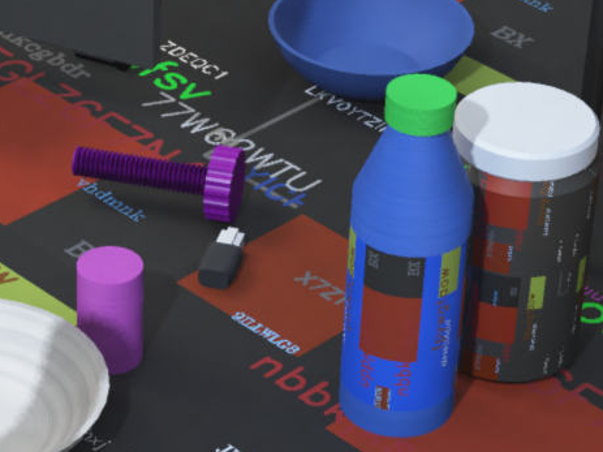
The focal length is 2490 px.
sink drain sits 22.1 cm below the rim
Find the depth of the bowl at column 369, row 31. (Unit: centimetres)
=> 142.9 cm.
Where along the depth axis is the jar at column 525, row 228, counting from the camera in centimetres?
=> 111.5 cm.
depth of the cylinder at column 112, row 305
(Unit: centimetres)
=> 114.2 cm.
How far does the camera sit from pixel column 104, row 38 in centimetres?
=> 112.7 cm.
